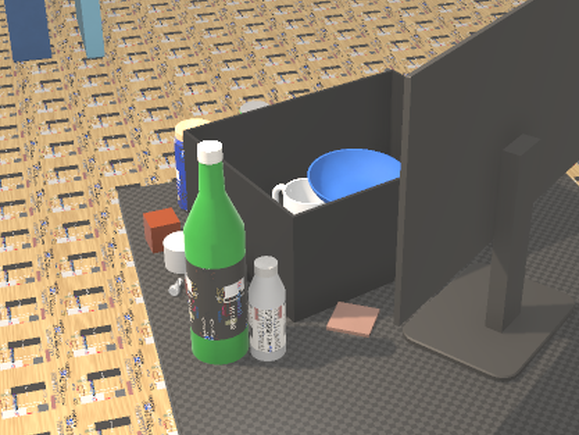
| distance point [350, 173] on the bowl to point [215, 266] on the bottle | 0.37 metres |
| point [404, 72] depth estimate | 4.04 metres |
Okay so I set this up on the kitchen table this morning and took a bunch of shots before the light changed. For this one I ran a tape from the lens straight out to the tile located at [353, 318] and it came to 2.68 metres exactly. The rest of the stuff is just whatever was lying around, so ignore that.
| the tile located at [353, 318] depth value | 2.68 metres |
